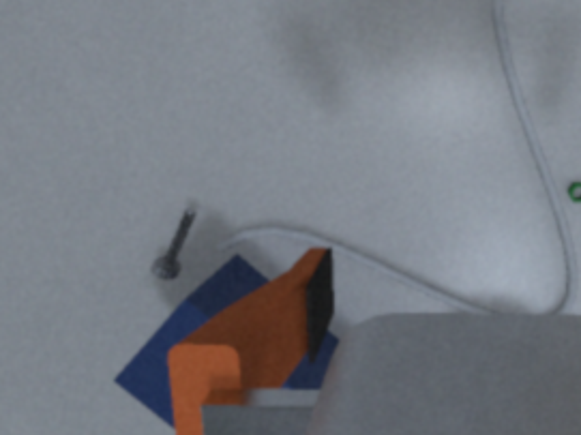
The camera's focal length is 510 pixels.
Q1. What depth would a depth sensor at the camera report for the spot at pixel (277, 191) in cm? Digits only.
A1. 29

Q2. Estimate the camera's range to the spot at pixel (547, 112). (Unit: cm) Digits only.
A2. 23.4

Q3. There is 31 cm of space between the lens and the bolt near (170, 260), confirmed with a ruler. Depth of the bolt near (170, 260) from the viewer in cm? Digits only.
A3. 31

